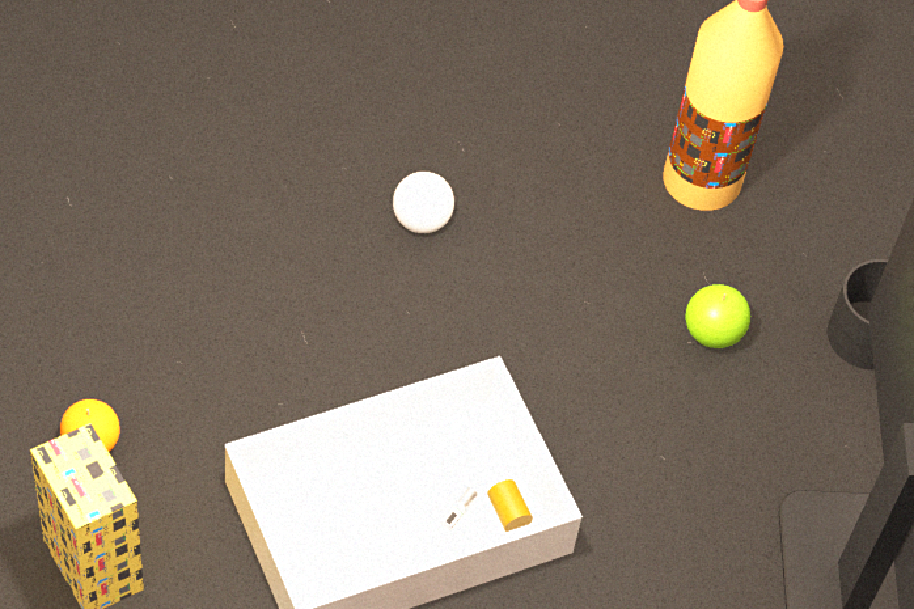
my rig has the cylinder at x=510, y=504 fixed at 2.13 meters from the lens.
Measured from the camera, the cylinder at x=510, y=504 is 2.13 meters away.
